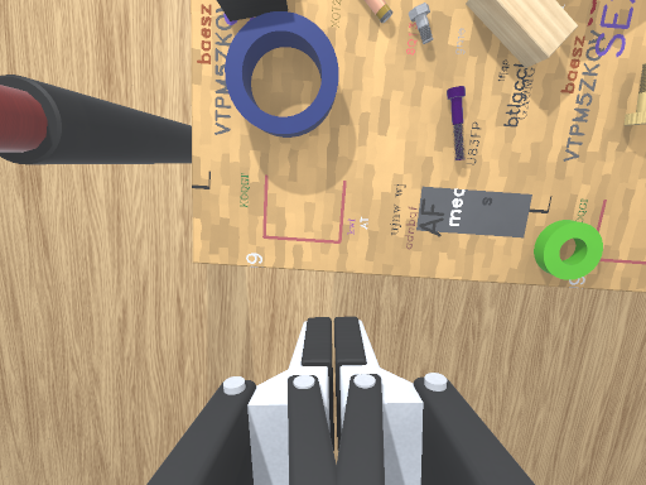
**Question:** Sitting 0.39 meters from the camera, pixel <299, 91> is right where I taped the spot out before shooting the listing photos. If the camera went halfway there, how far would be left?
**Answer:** 0.195 meters

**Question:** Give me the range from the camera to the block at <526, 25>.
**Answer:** about 0.341 meters

